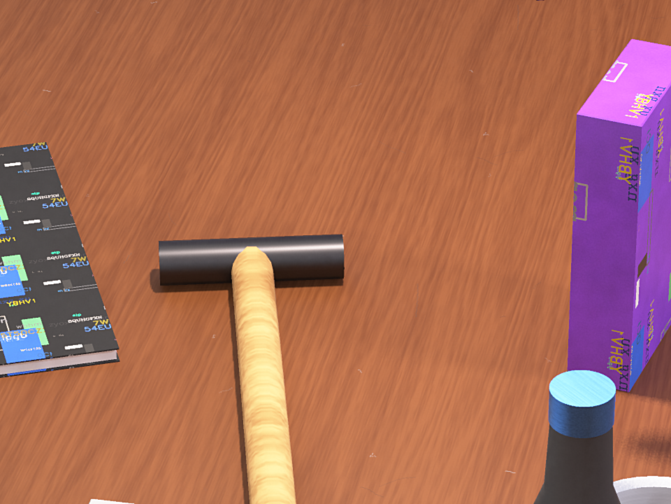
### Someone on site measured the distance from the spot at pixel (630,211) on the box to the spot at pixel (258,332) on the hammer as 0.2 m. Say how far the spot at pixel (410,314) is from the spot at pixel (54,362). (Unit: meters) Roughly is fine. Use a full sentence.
A string stretched from the spot at pixel (410,314) to the spot at pixel (54,362) would measure 0.2 m.

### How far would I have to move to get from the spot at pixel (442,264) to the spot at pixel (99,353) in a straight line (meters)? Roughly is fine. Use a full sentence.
Taking depth into account, the spot at pixel (442,264) and the spot at pixel (99,353) are 0.2 m apart.

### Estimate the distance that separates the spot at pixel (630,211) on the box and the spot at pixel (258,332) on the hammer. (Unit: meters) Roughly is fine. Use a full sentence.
A straight line from the spot at pixel (630,211) on the box to the spot at pixel (258,332) on the hammer would be 0.2 m long.

